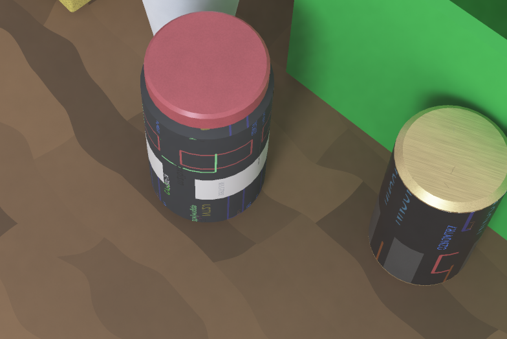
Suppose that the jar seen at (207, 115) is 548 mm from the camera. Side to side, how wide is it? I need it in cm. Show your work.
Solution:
Distance ≈ 54.8 cm, as given
Edges: (143, 116), (270, 116)
Span in pixels = 270 − 143 = 127 px
Focal length ≈ 1090 px
Physical span = distance × span in pixels / focal length = 54.8 × 127 / 1090 = 6.4 cm
